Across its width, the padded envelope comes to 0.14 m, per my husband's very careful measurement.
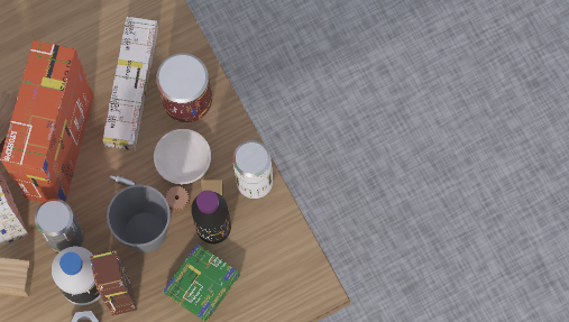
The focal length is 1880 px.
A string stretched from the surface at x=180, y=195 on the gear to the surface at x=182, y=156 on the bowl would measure 0.06 m.
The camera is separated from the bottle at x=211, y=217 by 2.59 m.
